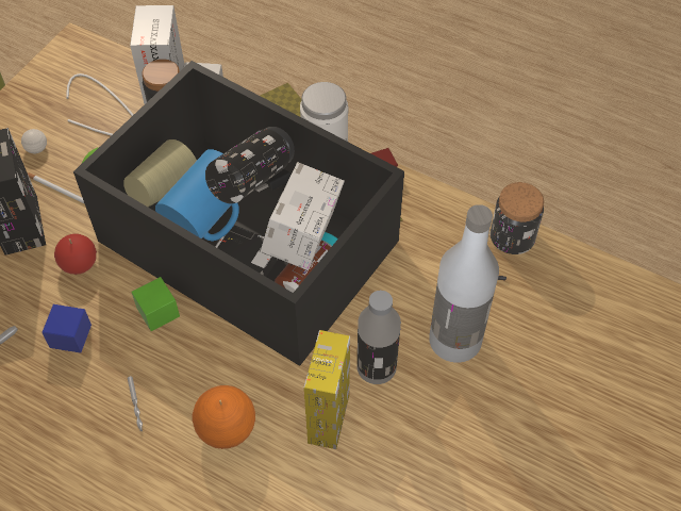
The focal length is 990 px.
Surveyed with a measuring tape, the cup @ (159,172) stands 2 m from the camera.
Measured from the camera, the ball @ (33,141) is 2.2 m away.
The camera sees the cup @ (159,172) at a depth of 2 m.
